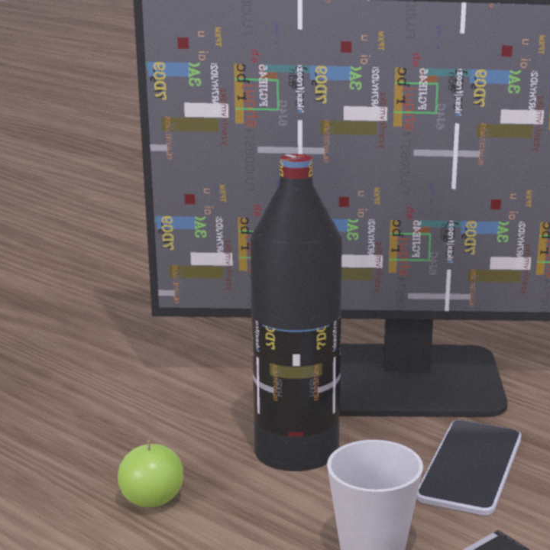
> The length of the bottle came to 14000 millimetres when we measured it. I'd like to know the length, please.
I think there's been a mix-up: it looks like 317 millimetres, not 14000 millimetres.
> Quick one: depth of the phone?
1022 millimetres.
